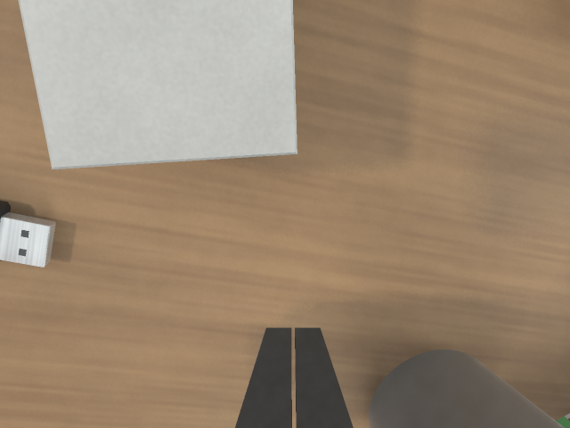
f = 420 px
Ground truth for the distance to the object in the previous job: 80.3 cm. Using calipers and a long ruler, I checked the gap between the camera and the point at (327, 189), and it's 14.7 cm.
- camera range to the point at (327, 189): 14.7 cm
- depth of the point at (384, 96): 14.1 cm
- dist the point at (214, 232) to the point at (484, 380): 11.1 cm
